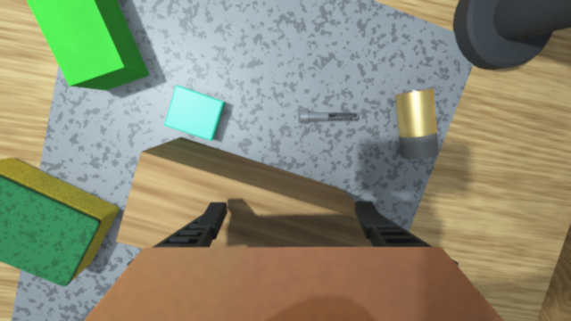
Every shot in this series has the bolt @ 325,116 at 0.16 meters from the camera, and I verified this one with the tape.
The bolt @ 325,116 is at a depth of 0.16 meters.
